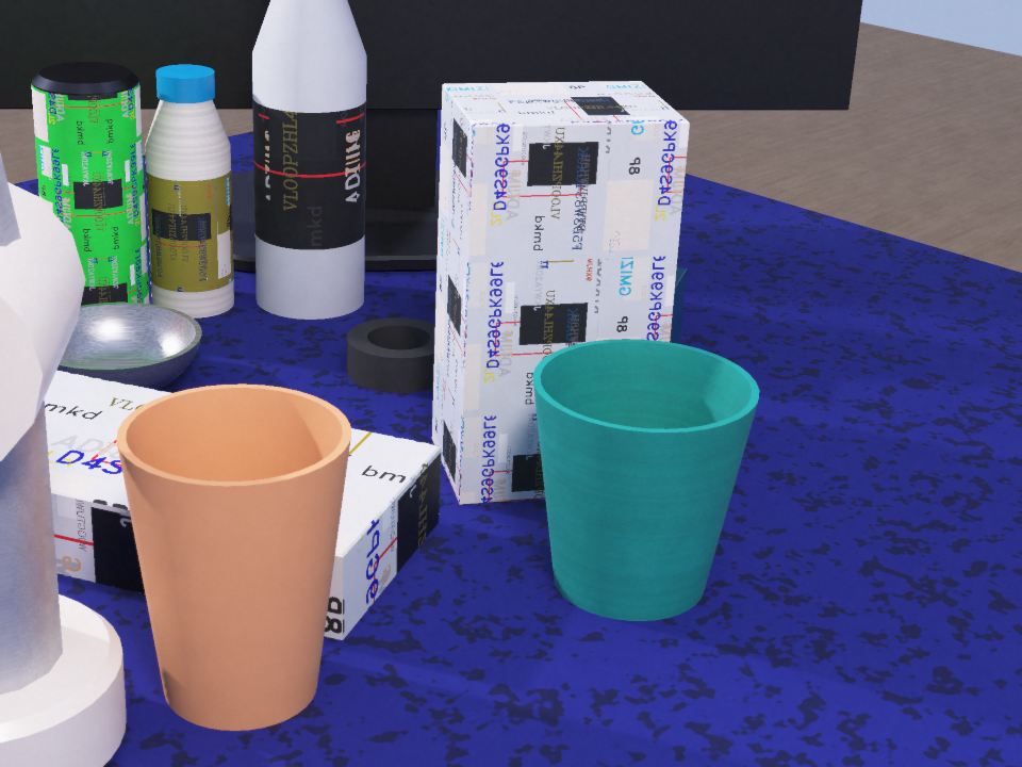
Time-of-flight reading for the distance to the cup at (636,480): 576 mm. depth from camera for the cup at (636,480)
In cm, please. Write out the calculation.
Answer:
Distance from the camera ≈ 57.6 cm (from the question)
No estimate is needed, so the answer is 57.6 cm.
